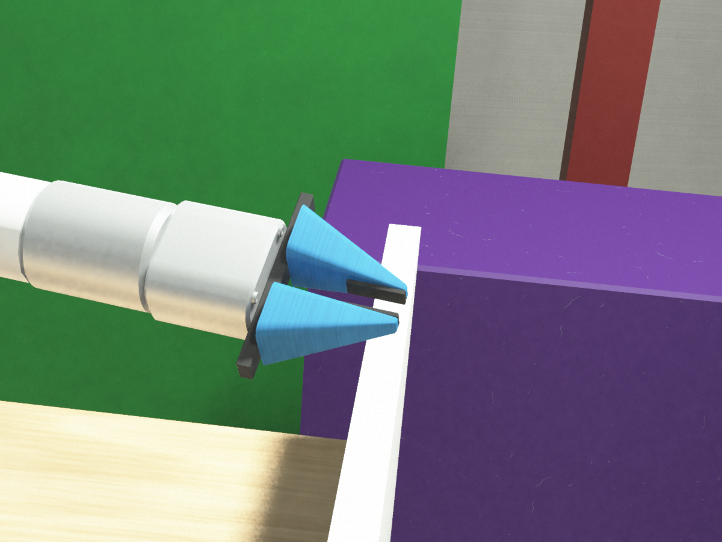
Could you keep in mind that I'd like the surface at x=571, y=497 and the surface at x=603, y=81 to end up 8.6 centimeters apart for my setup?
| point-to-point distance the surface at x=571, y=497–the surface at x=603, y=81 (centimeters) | 70 |
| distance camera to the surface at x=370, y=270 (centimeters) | 50.7 |
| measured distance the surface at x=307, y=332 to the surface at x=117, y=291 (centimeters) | 8.5 |
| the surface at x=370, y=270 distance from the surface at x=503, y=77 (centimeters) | 244.8 |
